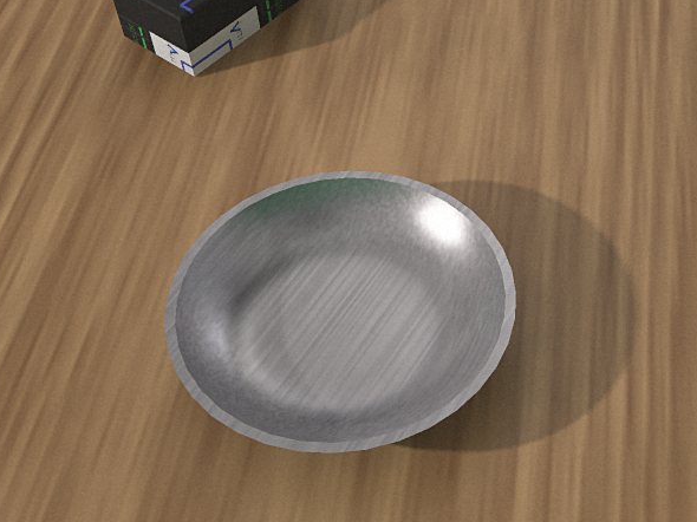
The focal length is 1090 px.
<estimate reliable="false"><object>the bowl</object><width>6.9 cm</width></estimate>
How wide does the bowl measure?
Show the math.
Distance from the camera ≈ 30.8 cm
Endpoints: (168, 346), (512, 277)
Apparent size = √((512 − 168)² + (346 − 277)²) = 351 px
Physical size = distance from the camera × apparent size ÷ focal length = 30.8 × 351 ÷ 1090 = 9.9 cm
